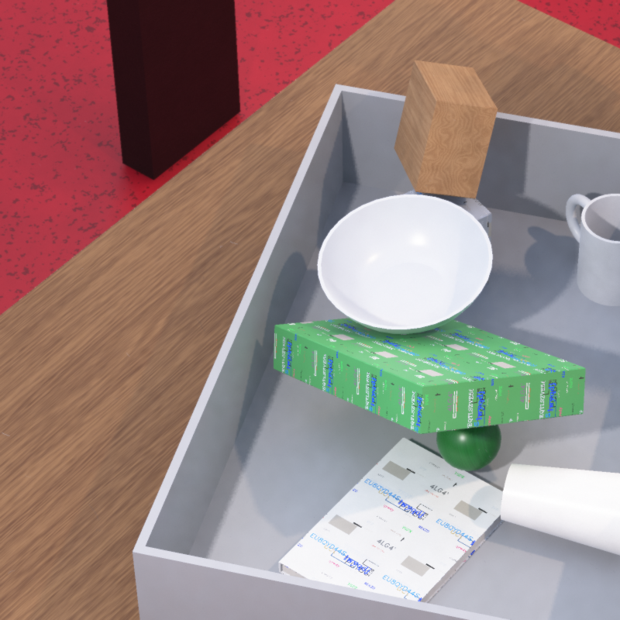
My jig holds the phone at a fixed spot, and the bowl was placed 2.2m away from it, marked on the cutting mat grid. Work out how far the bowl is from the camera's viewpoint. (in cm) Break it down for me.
Distance from the camera ≈ 220.0 cm (given)
No estimate is needed, so the answer is 220.0 cm.
